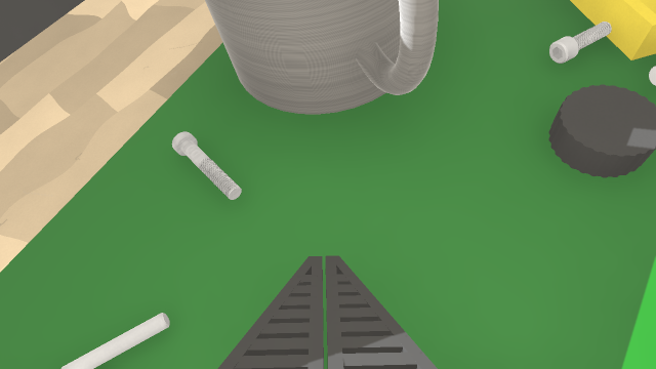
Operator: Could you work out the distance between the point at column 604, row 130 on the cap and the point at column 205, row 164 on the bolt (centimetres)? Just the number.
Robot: 14.1
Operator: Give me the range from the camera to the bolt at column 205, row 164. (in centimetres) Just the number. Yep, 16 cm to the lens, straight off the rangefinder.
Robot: 16
